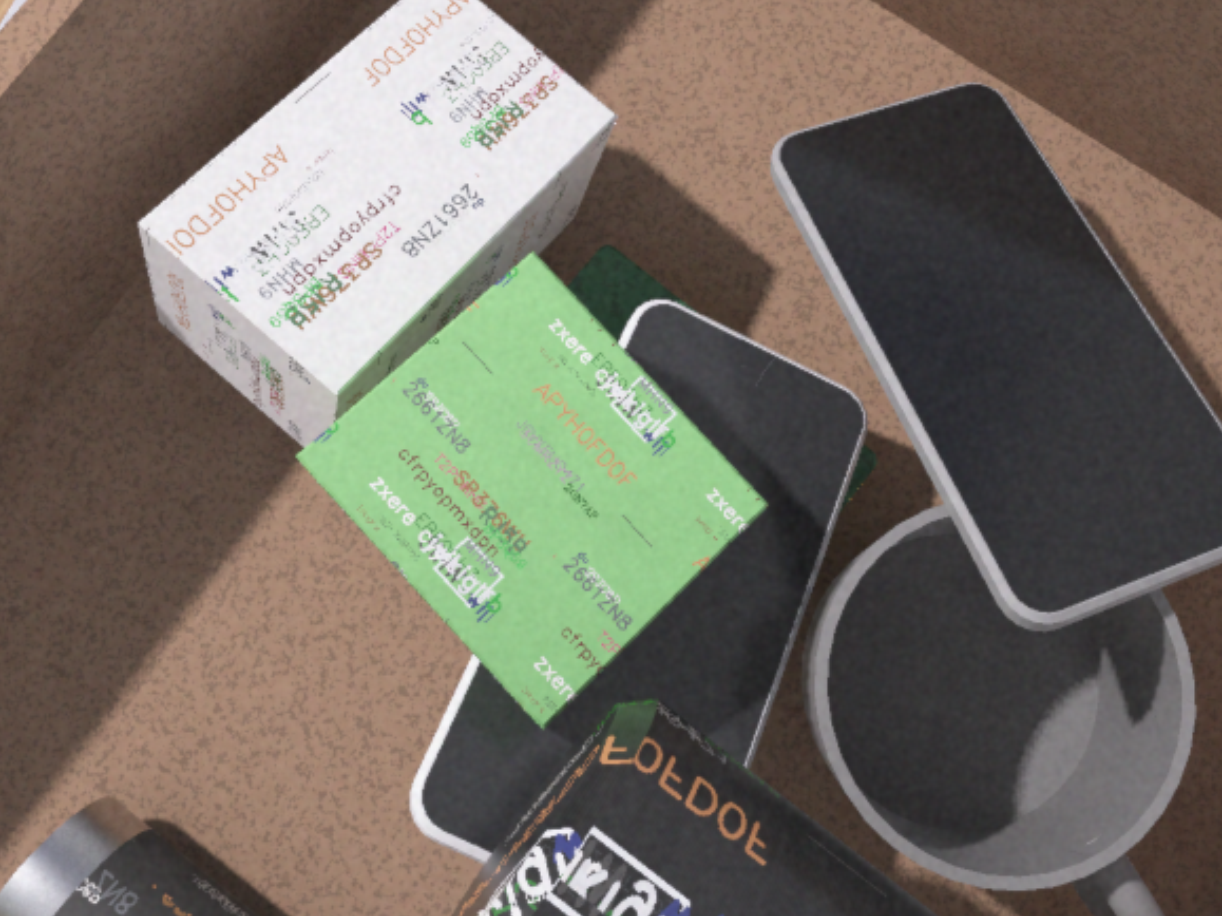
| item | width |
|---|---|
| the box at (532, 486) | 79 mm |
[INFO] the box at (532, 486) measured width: 79 mm.
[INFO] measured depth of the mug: 401 mm.
